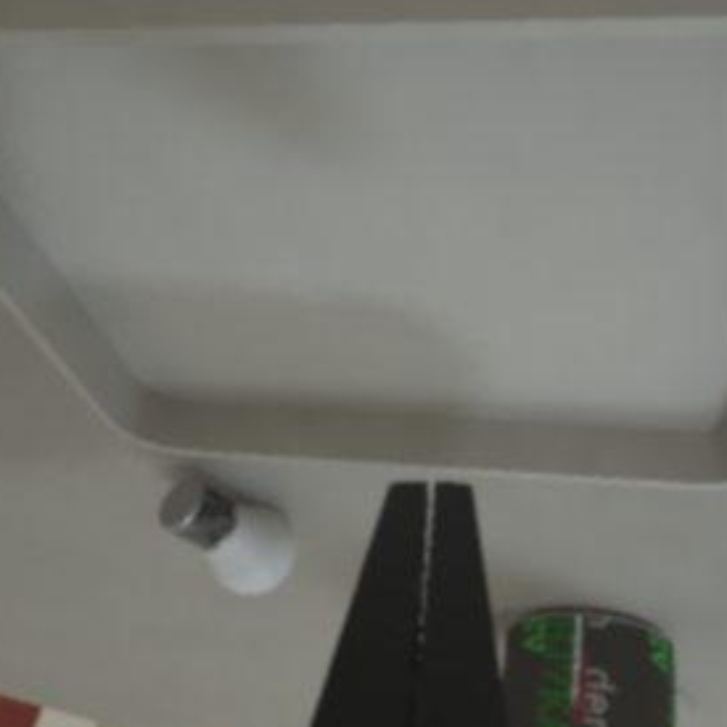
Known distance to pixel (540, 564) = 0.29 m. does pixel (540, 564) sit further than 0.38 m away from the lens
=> no
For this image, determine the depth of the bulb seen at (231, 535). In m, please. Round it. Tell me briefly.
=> In camera coordinates, the bulb seen at (231, 535) has a depth of 0.27 m.
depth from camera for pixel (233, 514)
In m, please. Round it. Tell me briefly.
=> Pixel (233, 514) sits 0.27 m from the camera.
